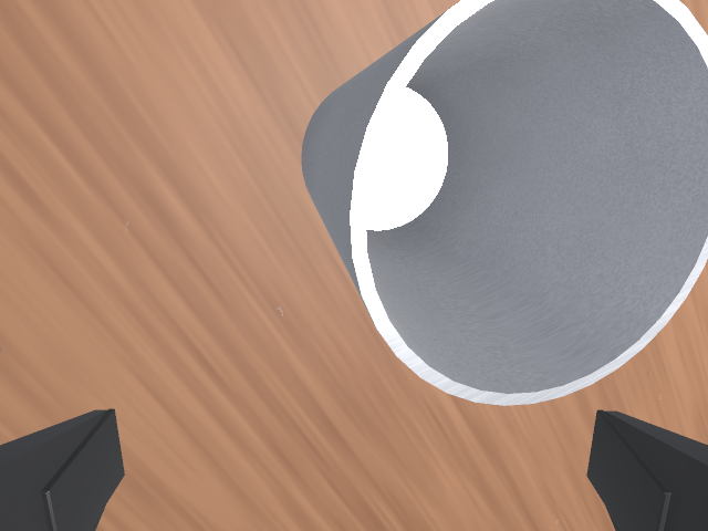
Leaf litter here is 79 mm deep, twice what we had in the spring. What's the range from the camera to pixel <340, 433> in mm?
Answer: 240 mm
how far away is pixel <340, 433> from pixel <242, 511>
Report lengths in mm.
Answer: 57 mm
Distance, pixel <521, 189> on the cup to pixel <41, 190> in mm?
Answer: 163 mm
